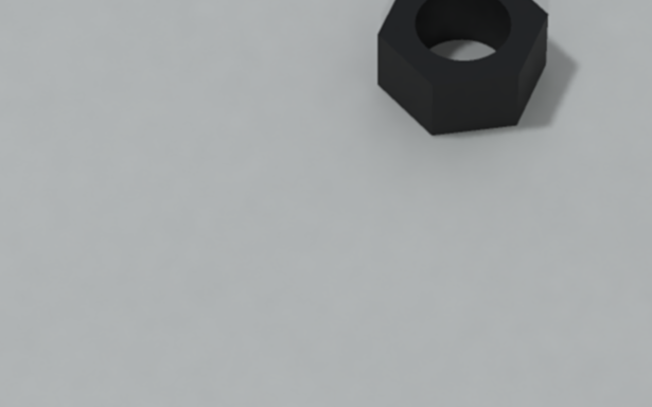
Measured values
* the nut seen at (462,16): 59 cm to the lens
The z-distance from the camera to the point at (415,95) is 58.1 cm.
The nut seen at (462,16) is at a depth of 59 cm.
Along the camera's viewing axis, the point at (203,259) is 57.1 cm out.
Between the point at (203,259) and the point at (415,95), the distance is 3.6 cm.
